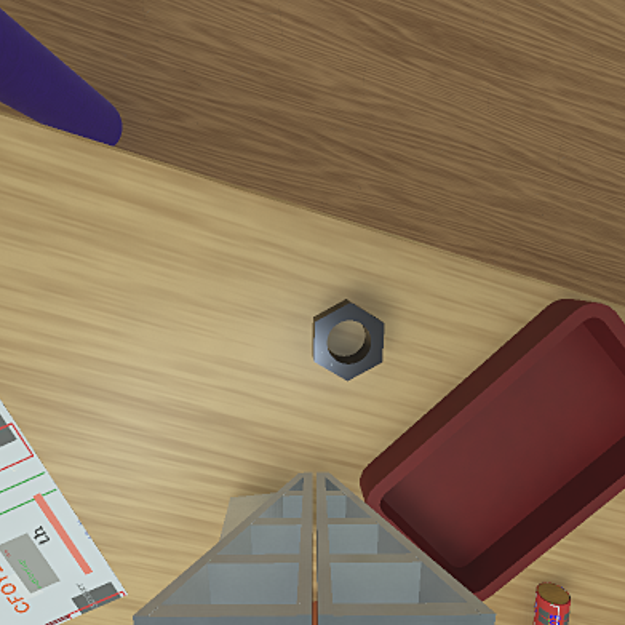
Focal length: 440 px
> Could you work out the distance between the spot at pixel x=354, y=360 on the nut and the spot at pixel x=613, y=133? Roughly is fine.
90 cm
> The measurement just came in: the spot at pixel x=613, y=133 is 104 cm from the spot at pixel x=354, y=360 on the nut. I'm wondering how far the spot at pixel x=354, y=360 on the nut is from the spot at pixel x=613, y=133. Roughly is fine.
104 cm
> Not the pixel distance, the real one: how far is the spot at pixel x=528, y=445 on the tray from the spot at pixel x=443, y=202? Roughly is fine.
77 cm
